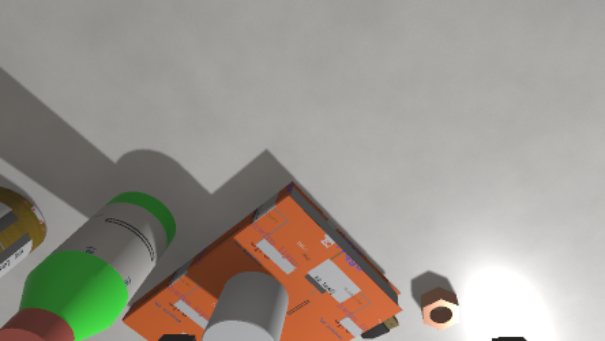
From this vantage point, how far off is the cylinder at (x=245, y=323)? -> 250 millimeters
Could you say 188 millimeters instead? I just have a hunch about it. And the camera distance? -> 250 millimeters
